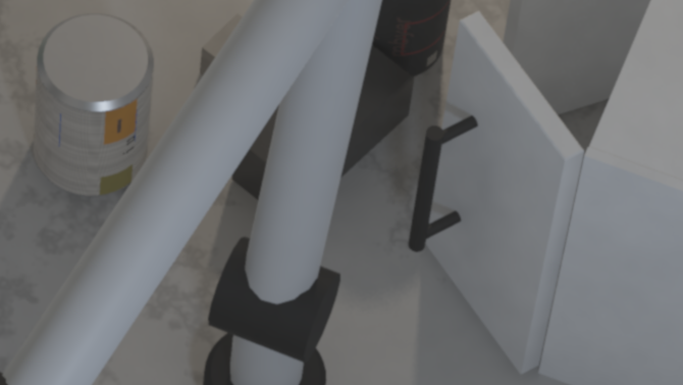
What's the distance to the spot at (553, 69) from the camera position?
326 centimetres

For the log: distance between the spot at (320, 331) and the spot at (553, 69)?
28 centimetres

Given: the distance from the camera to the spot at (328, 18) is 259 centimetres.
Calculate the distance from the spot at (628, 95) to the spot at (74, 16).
36 centimetres

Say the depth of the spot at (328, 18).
259 centimetres

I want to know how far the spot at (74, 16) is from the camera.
292 centimetres

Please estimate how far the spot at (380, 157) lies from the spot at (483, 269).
13 centimetres

